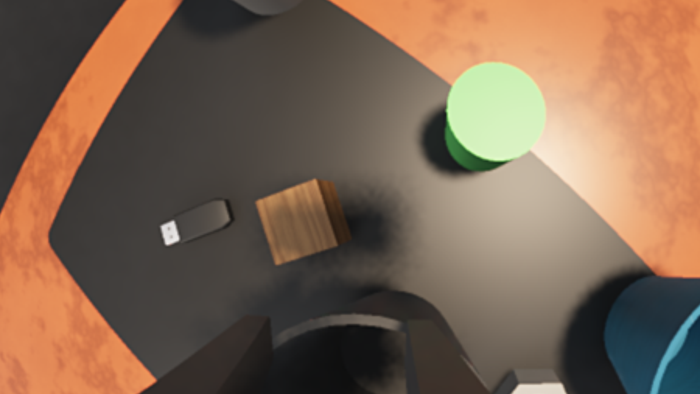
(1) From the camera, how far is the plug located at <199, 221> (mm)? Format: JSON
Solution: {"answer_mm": 228}
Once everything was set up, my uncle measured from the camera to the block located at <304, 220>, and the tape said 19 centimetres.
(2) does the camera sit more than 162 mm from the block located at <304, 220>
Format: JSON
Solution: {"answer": true}
